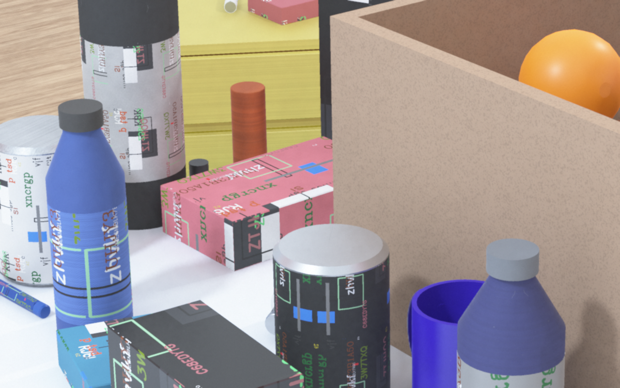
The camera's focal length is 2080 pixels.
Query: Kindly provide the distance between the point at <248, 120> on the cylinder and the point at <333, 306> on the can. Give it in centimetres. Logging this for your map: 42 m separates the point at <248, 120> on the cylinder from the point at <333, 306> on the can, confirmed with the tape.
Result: Roughly 41.6 cm. The 42 m figure must have the wrong number or unit.
